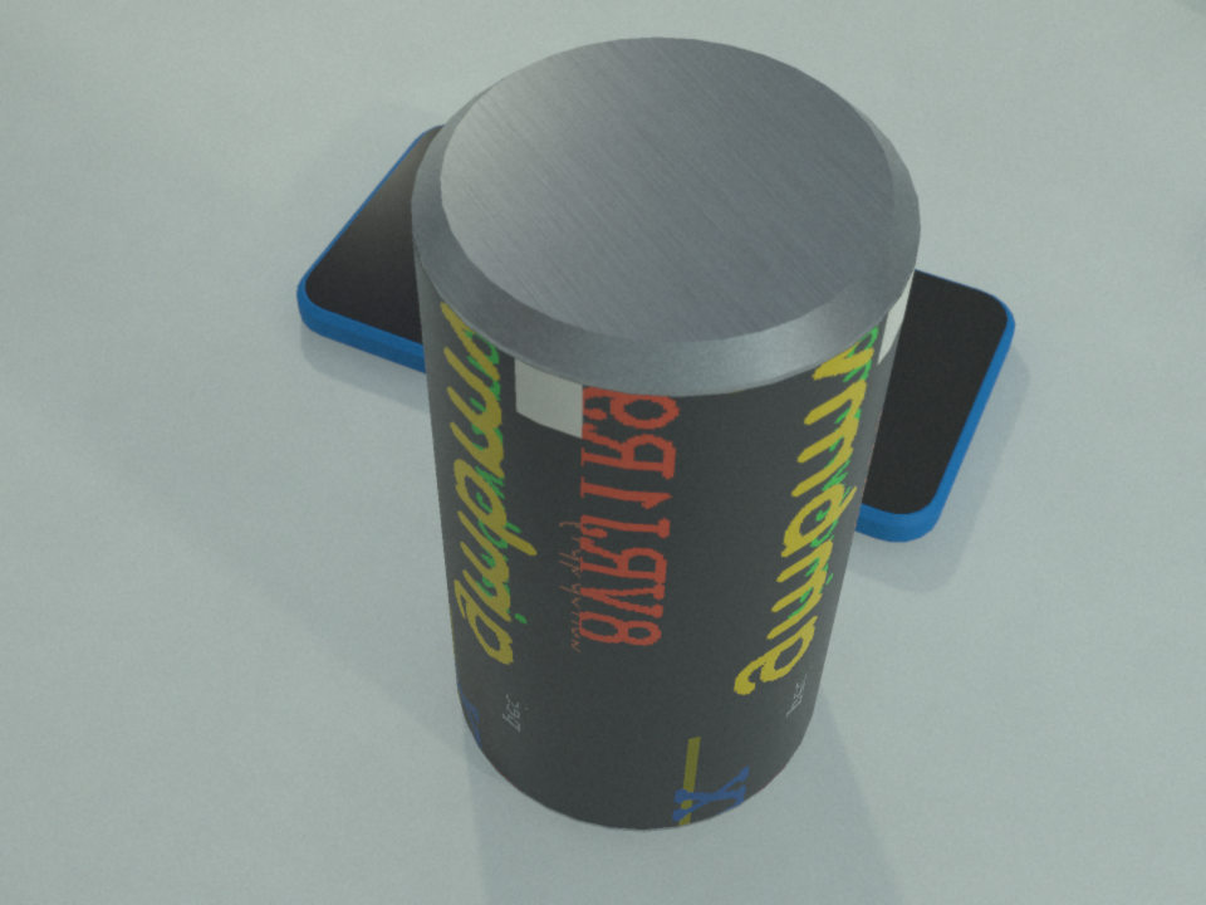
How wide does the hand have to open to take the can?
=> 0.063 m.
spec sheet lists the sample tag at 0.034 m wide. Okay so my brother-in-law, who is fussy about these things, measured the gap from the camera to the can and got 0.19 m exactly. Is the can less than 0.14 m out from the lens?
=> No.
